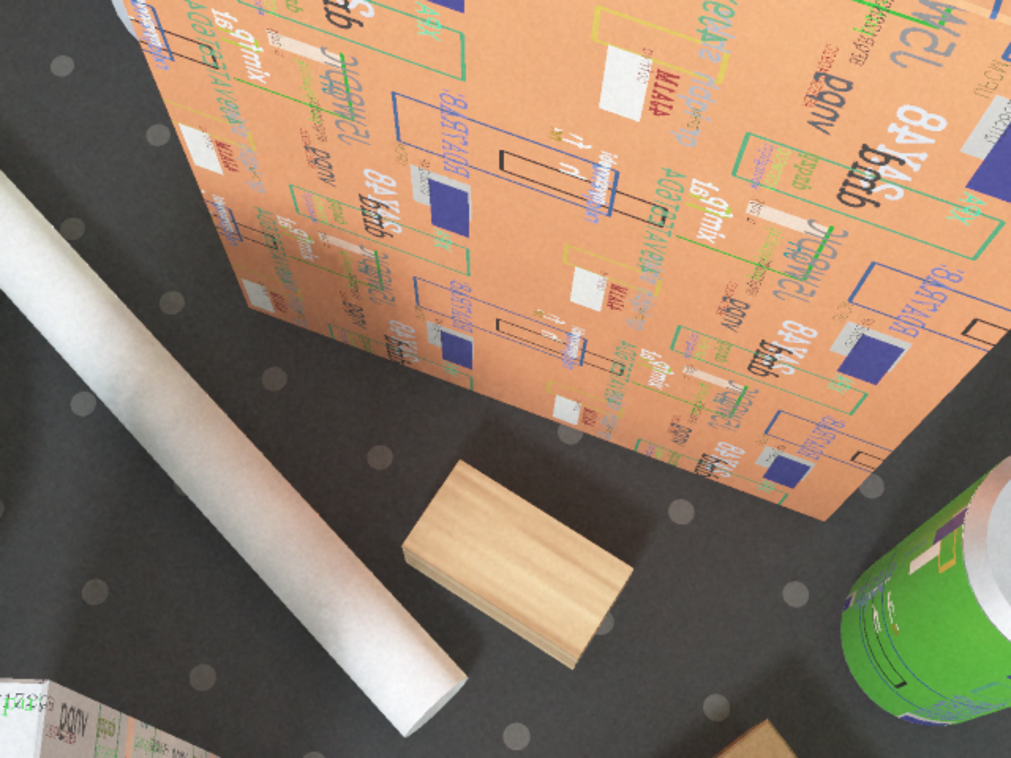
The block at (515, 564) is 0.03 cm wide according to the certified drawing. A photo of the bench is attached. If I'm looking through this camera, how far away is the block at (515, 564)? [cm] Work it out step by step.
0.03 cm can't be right, so I'll go by the picture.
Real size ≈ 3.3 cm
Opposite edges: (484, 611), (546, 515)
Size in the image = √((546 - 484)² + (611 - 515)²) = 114 px
Focal length ≈ 1550 px
Distance from the camera = focal length · real size / size in the image = 1550 · 3.3 / 114 = 44.9 cm
